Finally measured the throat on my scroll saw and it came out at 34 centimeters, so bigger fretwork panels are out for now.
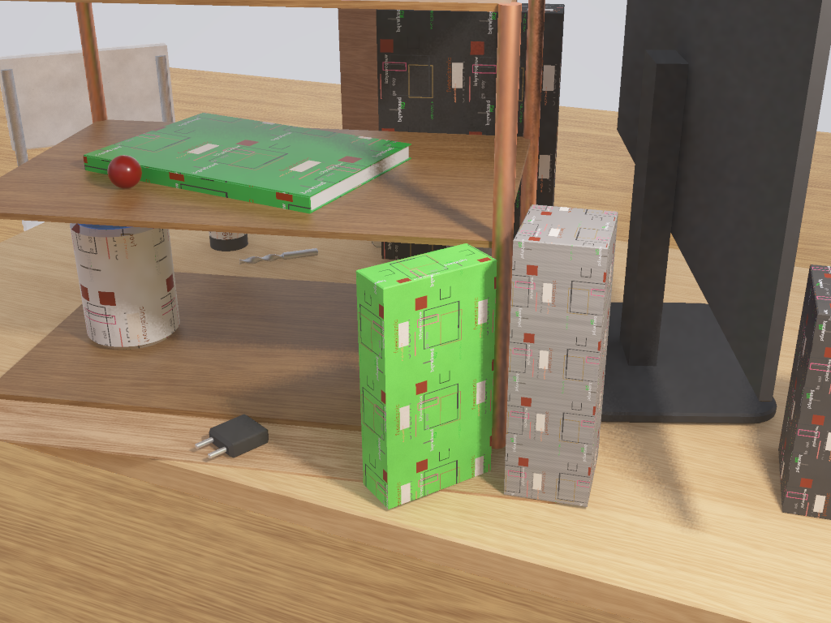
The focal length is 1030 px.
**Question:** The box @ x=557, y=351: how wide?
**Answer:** I'd say 6.8 centimeters.

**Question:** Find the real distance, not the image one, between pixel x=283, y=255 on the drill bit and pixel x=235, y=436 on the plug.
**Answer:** The distance is about 40 centimeters.

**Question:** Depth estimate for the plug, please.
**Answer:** That's 81.5 centimeters.

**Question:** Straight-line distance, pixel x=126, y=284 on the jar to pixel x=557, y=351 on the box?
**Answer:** Somewhere around 43.2 centimeters.

